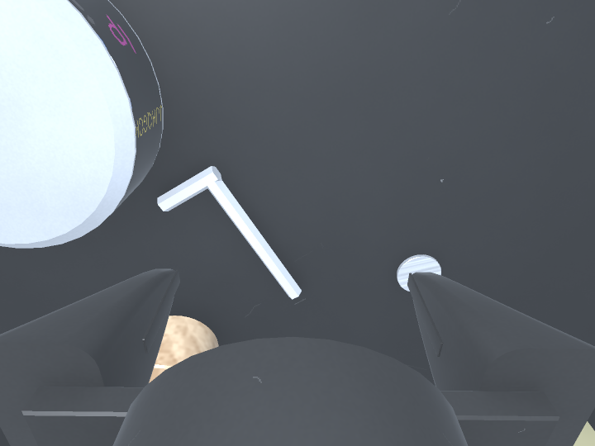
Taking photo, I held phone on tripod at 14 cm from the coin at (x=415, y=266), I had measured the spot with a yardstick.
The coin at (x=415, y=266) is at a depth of 14 cm.
